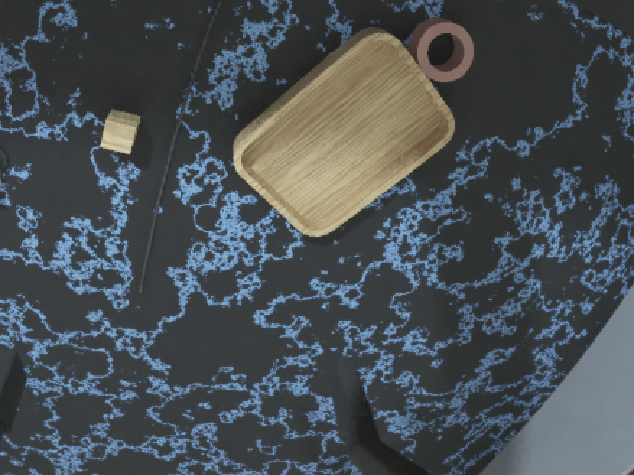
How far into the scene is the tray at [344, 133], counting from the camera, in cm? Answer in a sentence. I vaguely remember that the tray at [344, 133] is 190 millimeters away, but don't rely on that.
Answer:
Measured from the camera, the tray at [344, 133] is 41.8 cm away.
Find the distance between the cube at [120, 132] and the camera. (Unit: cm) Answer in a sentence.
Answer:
The camera is separated from the cube at [120, 132] by 36.1 cm.
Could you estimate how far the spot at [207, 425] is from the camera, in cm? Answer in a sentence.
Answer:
The z-distance from the camera to the spot at [207, 425] is 62.6 cm.
